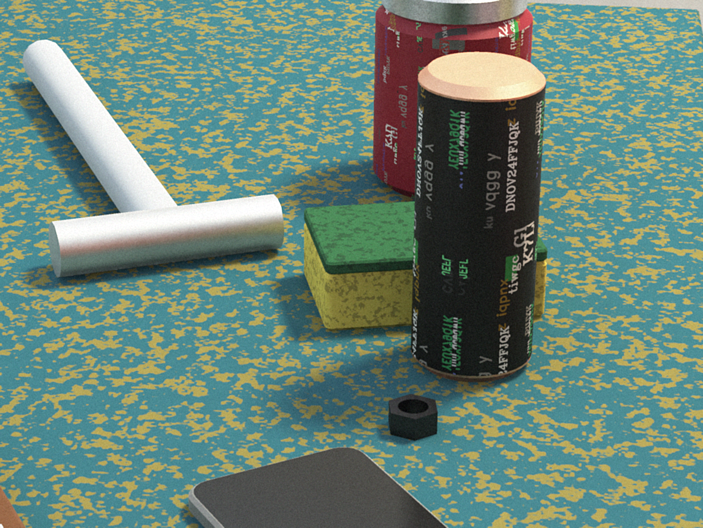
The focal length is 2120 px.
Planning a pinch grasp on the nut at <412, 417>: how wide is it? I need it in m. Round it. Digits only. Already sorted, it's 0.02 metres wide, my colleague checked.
0.02
